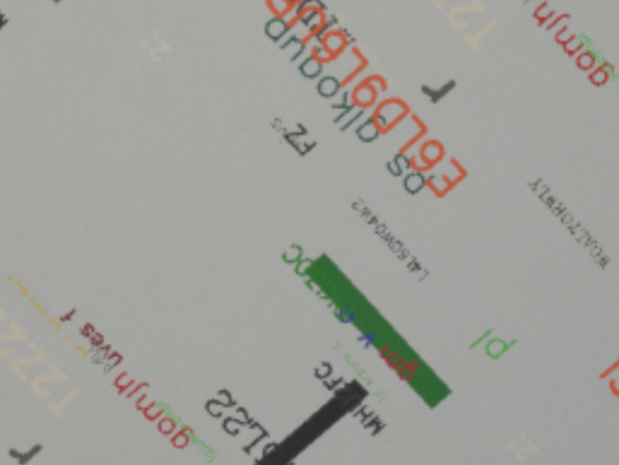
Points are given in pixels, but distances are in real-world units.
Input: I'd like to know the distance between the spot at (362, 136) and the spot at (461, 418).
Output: 5.1cm
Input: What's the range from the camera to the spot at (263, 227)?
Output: 19.4cm
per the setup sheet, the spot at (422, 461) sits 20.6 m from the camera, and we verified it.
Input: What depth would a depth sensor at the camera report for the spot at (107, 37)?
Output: 18.5cm
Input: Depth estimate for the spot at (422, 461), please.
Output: Roughly 20.6cm. The 20.6 m figure must have the wrong number or unit.
